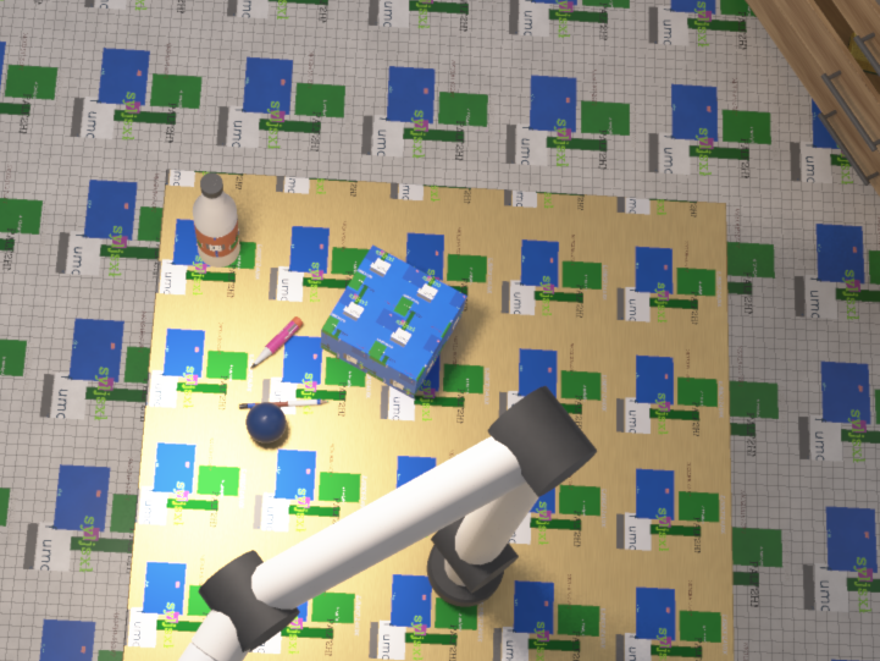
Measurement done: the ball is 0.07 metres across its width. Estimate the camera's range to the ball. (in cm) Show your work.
Physical size = 7.0 cm (as stated)
Edges: (252, 436), (280, 408)
Size in the image = √((280 − 252)² + (436 − 408)²) = 40 px
Focal length ≈ 1730 px
Distance = focal length × physical size ÷ size in the image = 1730 × 7.0 ÷ 40 = 302.8 cm
